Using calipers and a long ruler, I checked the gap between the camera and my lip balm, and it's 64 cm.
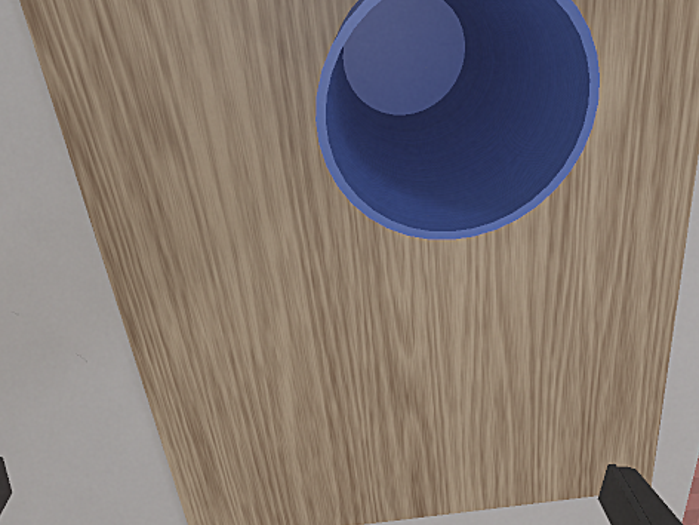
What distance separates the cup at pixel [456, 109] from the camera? 28.5 cm
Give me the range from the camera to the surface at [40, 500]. 40.3 cm
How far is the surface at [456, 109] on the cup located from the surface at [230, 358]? 18.3 cm
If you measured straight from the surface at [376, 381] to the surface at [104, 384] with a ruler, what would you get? 15.8 cm
